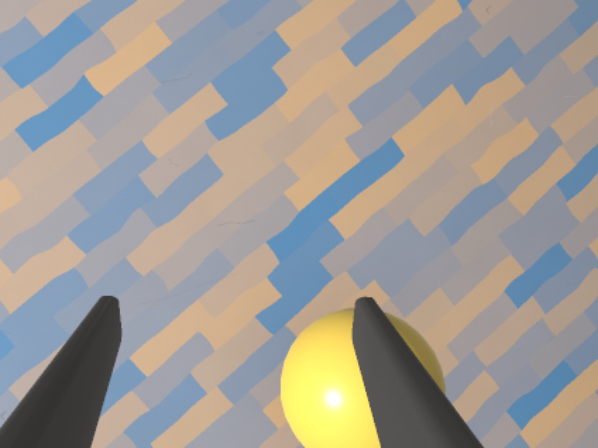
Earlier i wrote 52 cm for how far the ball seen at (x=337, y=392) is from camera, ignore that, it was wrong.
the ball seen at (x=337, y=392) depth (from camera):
19.2 cm
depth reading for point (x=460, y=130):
27.4 cm
